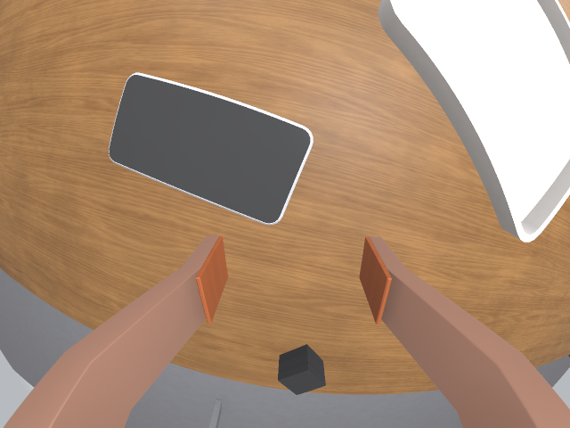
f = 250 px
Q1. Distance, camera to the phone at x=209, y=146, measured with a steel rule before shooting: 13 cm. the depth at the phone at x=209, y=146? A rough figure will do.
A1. 13 cm

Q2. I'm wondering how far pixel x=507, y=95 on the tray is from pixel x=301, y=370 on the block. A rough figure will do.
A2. 24 cm

